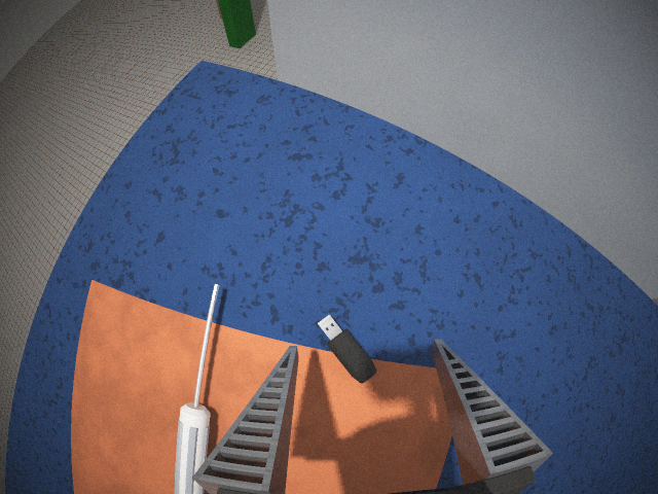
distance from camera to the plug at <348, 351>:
0.149 m
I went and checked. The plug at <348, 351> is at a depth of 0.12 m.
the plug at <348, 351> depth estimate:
0.12 m
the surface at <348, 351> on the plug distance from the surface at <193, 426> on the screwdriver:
0.077 m
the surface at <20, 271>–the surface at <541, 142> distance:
1.681 m
